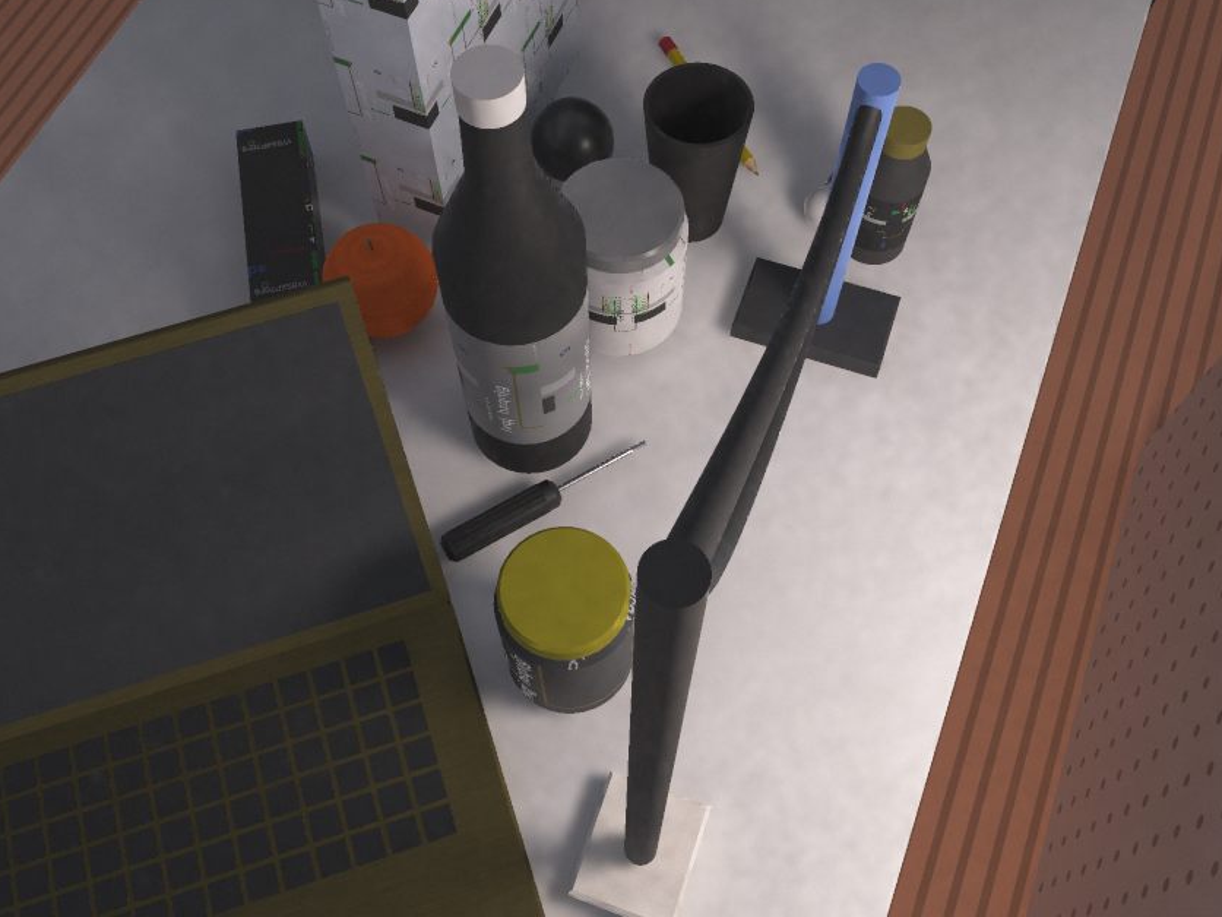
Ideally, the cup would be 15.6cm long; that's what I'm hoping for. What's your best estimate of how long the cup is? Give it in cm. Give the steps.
Distance ≈ 78.7 cm
Edge pixels: (698, 63), (698, 240)
Span in pixels = 240 - 63 = 177 px
Focal length ≈ 1230 px
True span = distance × span in pixels / focal length = 78.7 × 177 / 1230 = 11.3 cm
